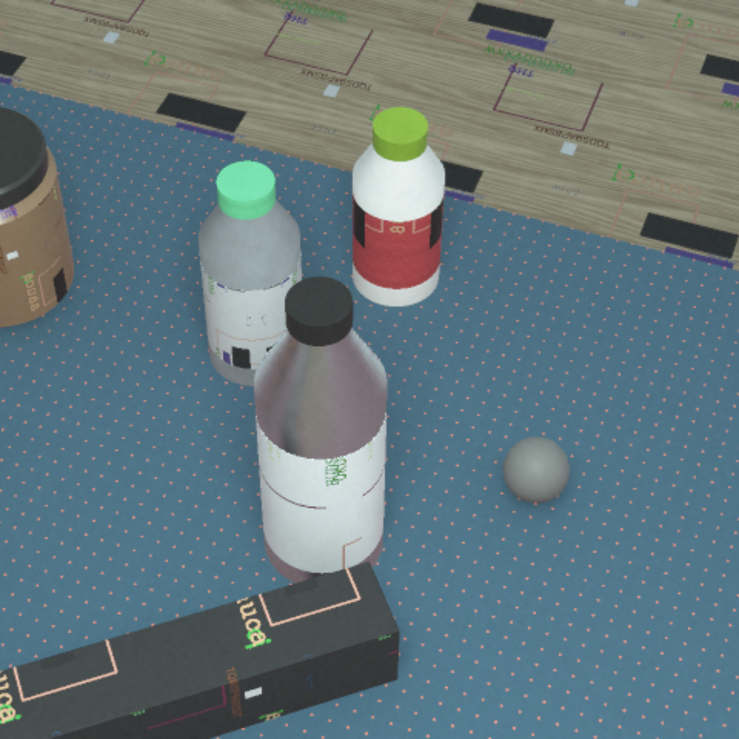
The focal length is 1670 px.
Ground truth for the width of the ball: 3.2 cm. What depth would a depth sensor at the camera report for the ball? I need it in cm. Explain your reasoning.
Real size: about 3.2 cm (as stated)
Opposite edges: (504, 470), (568, 470)
Apparent size = 568 - 504 = 64 px
Depth = focal length * real size / apparent size = 1670 * 3.2 / 64 = 83.5 cm
